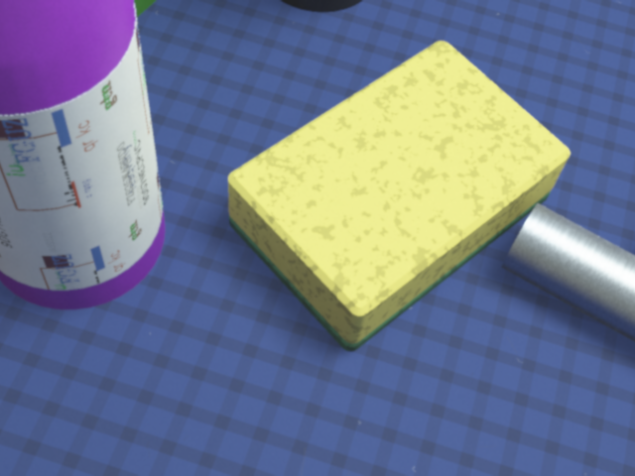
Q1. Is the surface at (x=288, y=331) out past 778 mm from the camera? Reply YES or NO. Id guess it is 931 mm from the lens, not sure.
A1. NO.

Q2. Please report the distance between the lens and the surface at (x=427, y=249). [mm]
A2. The surface at (x=427, y=249) sits 302 mm from the camera.

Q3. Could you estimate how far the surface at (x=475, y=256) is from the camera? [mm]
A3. The camera is separated from the surface at (x=475, y=256) by 339 mm.

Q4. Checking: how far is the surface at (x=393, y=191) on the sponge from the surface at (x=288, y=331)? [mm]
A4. The direct distance between the surface at (x=393, y=191) on the sponge and the surface at (x=288, y=331) works out to 60 mm.

